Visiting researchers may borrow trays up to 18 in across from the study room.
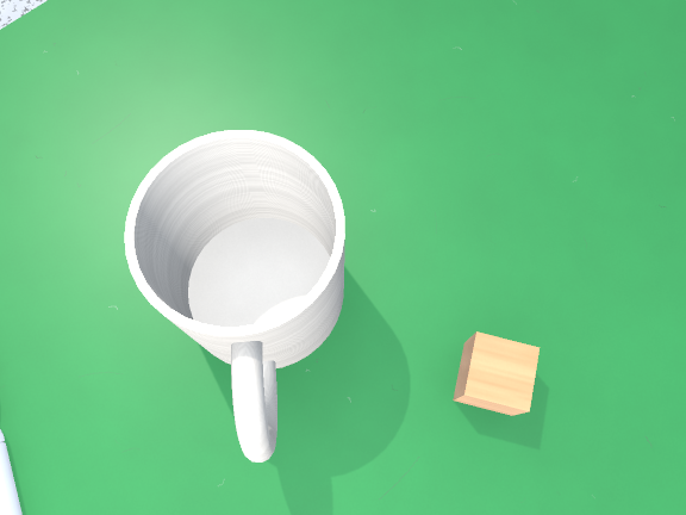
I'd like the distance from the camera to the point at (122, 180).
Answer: Around 11.3 in.
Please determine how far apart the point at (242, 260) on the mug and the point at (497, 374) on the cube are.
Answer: I get 4.6 in.
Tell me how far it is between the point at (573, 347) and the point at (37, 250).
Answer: It's about 9.4 in.
